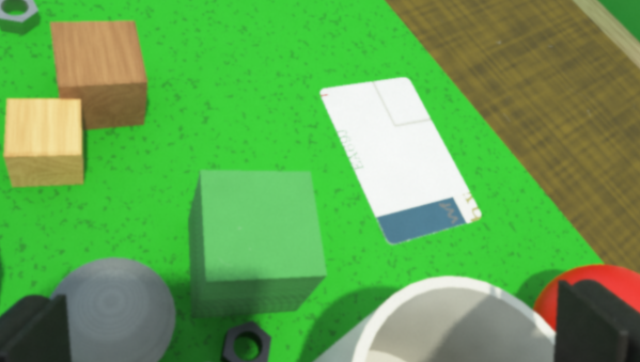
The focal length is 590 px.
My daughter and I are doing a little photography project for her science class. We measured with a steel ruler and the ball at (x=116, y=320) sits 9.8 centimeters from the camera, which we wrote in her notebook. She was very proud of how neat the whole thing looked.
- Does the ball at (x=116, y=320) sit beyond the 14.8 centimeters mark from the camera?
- no
